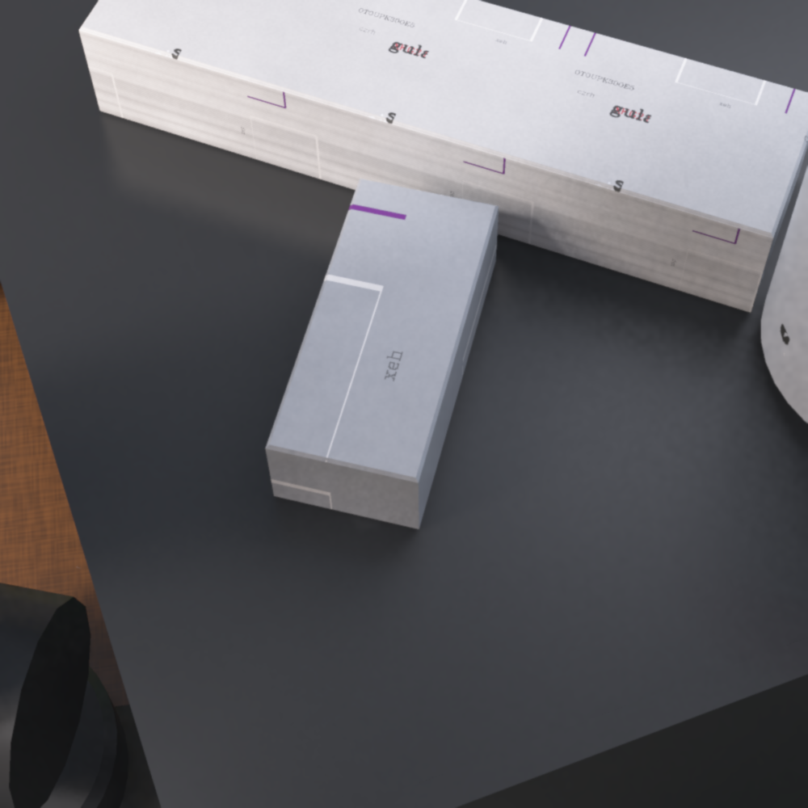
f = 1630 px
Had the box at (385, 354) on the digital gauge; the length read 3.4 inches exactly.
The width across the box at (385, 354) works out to 1.6 inches.
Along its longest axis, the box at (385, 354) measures 3.4 inches.
